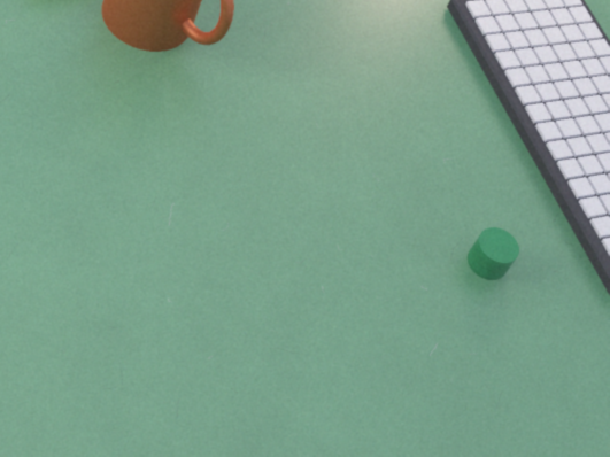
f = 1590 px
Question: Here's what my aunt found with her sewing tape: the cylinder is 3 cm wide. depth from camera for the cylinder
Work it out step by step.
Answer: Actual size = 3.0 cm (as stated)
Opposite edges: (476, 242), (510, 265)
Size in pixels = sqrt((510 - 476)^2 + (265 - 242)^2) = 41 px
Depth = focal length * actual size / size in pixels = 1590 * 3.0 / 41 = 116.3 cm
